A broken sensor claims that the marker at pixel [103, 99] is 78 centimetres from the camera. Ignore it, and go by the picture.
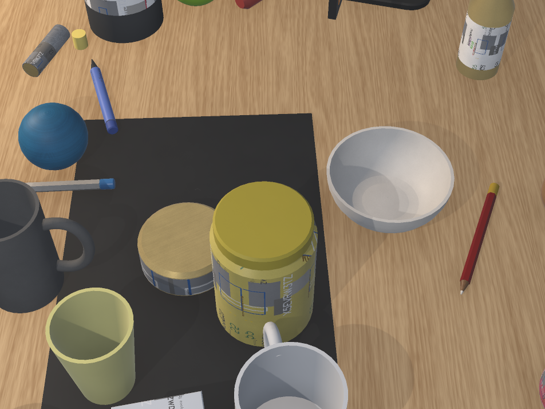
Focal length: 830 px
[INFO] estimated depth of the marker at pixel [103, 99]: 88.7 centimetres
